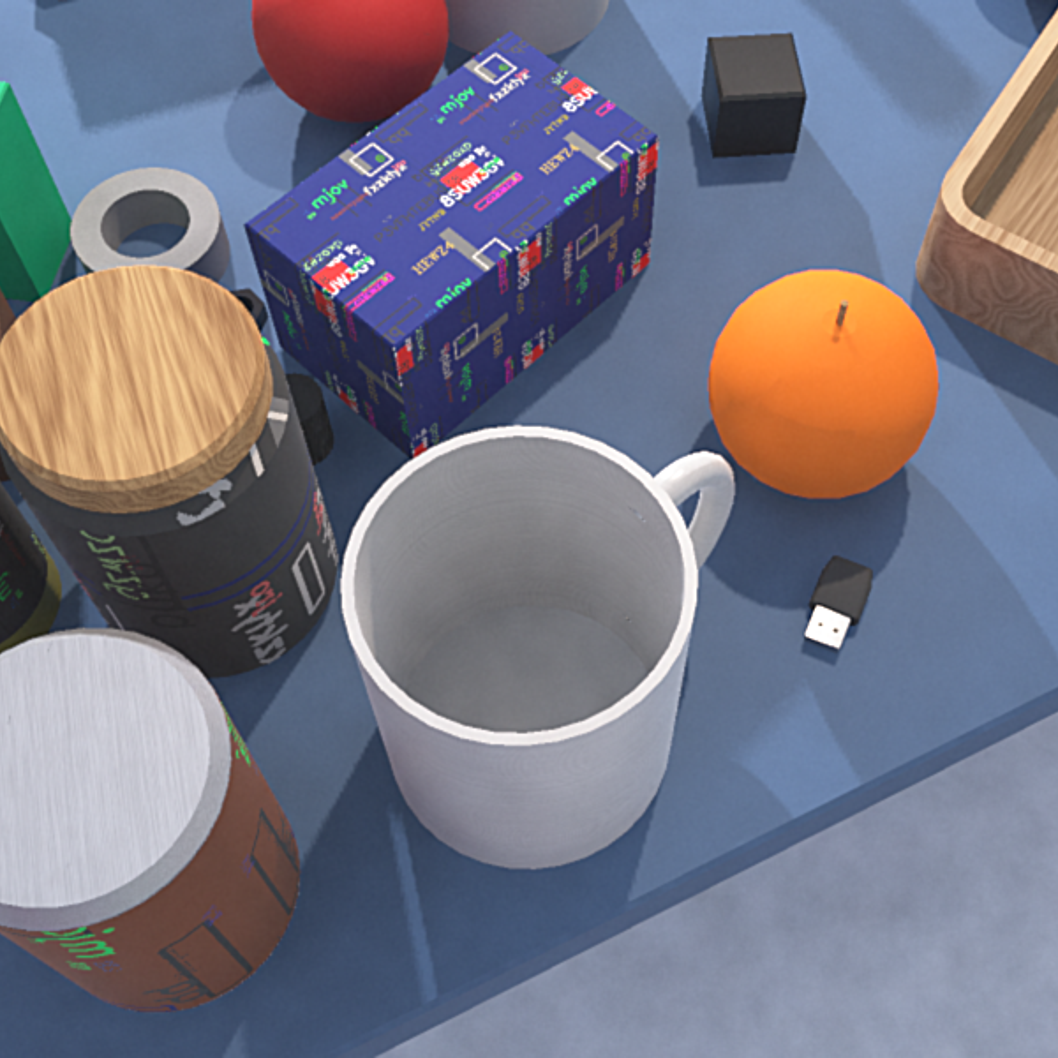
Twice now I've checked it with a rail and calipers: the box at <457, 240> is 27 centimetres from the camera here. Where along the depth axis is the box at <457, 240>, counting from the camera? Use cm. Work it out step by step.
Distance: about 27.0 cm, as given
Answer: 27.0 cm
